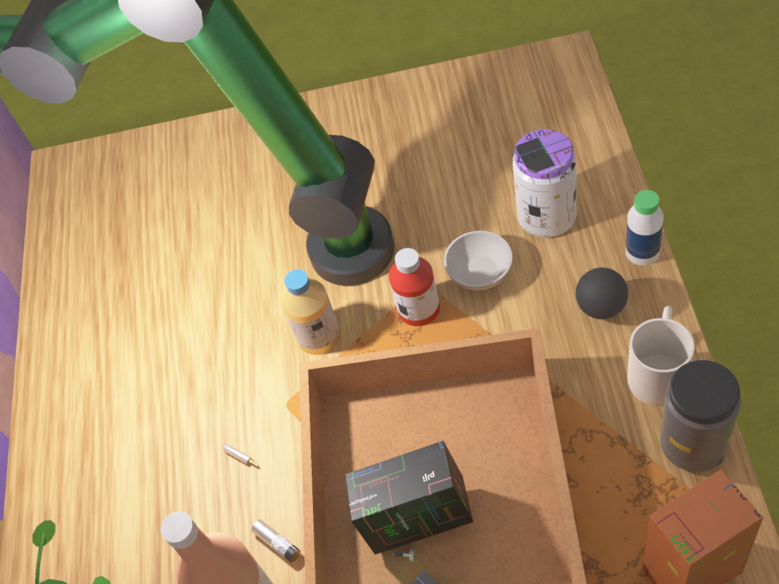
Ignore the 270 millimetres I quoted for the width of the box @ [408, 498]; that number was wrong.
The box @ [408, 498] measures 134 millimetres across.
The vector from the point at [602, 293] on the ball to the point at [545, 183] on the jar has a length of 160 millimetres.
